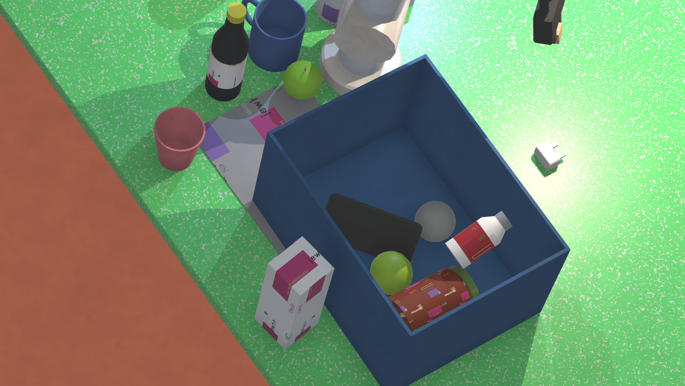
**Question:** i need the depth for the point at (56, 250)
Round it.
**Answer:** Roughly 4.8 meters.

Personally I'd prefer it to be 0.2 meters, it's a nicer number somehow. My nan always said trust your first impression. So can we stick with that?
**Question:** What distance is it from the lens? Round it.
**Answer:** Roughly 4.8 meters.

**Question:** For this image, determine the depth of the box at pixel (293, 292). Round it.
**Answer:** Roughly 3.6 meters.

